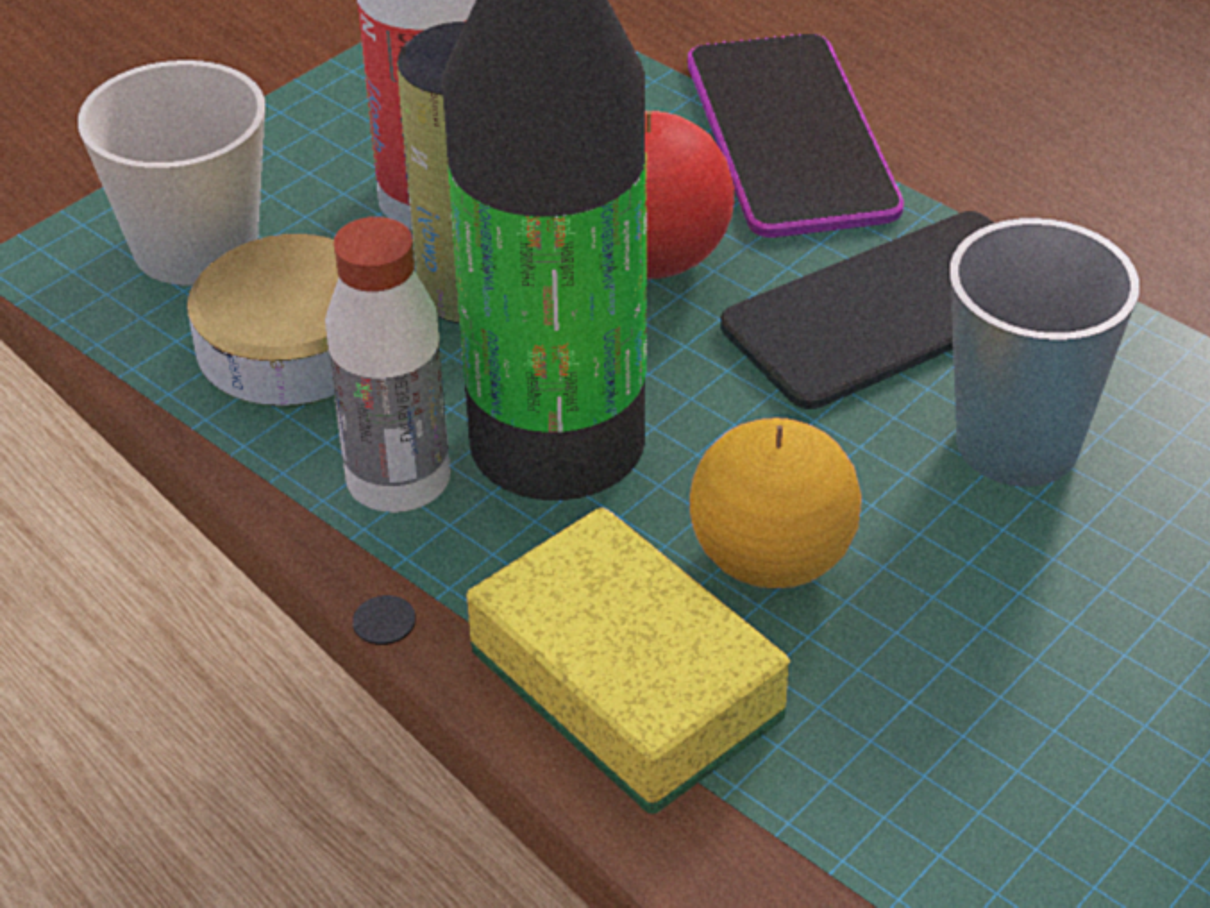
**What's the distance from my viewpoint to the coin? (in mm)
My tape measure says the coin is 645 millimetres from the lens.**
645 millimetres

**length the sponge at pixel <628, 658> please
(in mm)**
85 millimetres

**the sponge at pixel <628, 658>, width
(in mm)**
57 millimetres

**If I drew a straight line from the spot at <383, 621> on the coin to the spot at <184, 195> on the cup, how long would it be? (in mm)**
175 millimetres

